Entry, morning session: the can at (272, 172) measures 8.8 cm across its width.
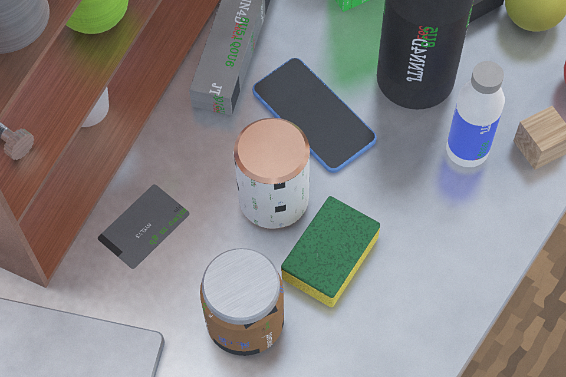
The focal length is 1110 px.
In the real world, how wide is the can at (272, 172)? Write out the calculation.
Physical size = 8.8 cm, as given
No estimate is needed, so the answer is 8.8 cm.
